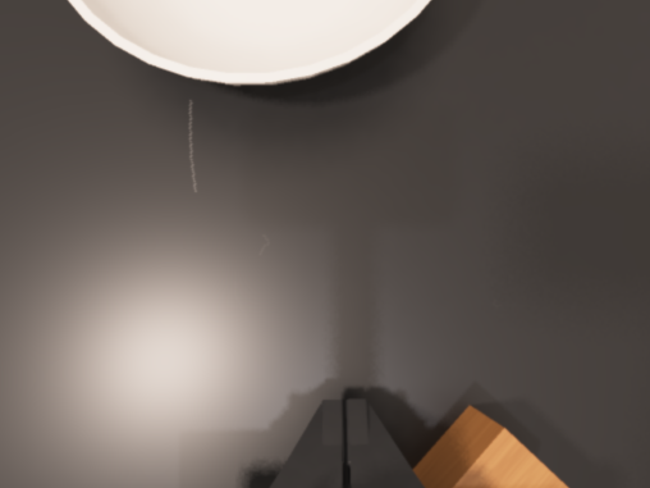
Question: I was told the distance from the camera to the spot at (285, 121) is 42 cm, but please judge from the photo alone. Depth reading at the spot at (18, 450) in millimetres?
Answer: 185 millimeters

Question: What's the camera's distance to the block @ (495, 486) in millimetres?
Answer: 146 millimeters

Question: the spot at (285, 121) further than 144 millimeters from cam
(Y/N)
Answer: Y

